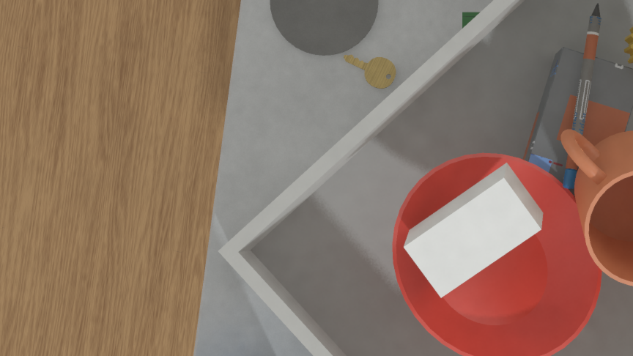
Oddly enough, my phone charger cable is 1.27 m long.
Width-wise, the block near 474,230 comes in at 0.05 m.
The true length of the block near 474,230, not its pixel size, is 0.09 m.
